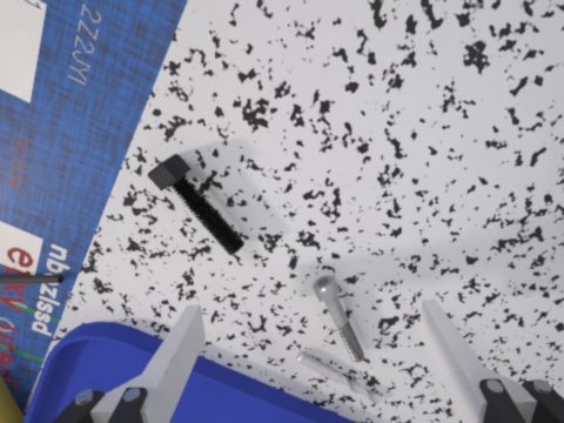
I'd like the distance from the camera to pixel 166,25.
The camera is 0.128 m from pixel 166,25.
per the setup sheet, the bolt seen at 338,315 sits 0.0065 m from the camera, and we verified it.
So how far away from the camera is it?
About 0.162 m, going by the photo. Is 0.0065 m a typo?
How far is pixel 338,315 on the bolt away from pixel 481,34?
I'd say 0.14 m.
